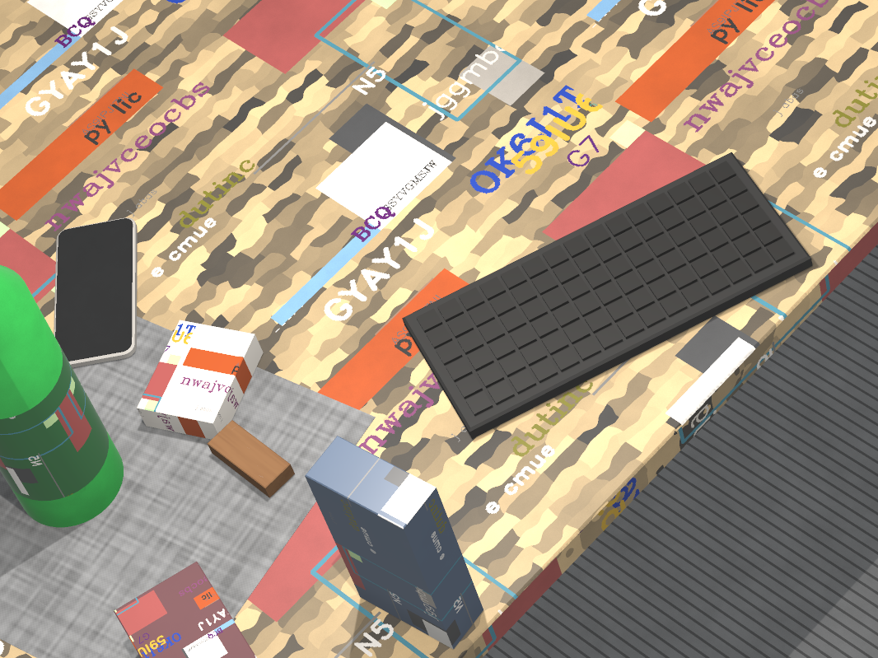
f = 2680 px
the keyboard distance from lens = 2.11 metres
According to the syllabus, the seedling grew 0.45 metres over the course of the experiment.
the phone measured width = 0.07 metres
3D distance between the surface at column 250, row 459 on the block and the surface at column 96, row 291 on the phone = 0.24 metres
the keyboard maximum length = 0.3 metres
